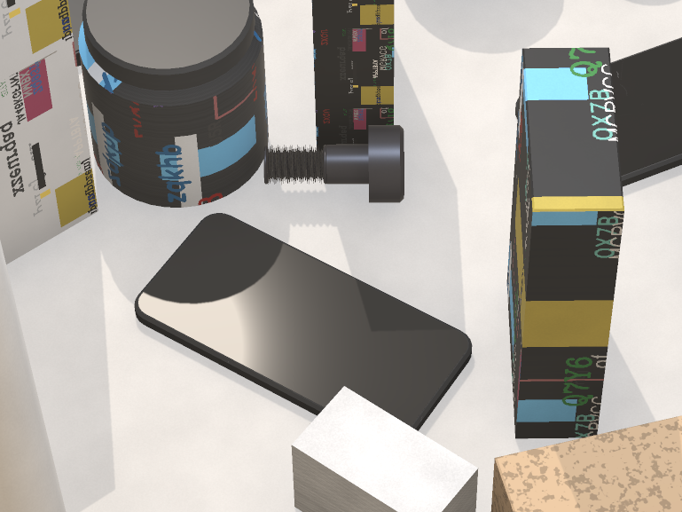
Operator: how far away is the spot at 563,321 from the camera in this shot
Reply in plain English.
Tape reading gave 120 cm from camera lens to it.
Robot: The answer is 120 cm.
